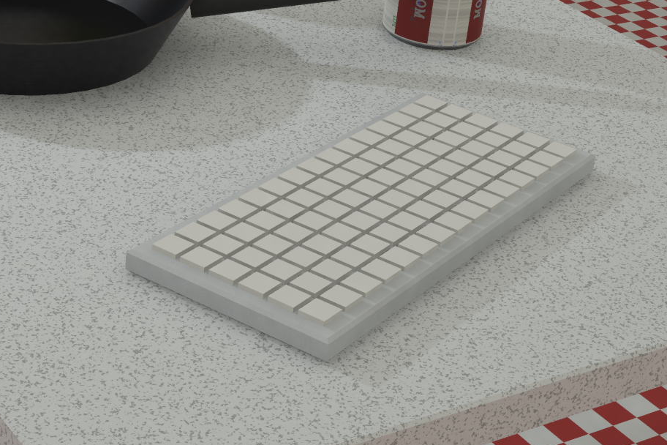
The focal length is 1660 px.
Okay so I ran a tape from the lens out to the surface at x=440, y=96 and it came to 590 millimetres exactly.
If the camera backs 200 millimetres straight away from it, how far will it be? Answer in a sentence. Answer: It works out to 790 millimetres.
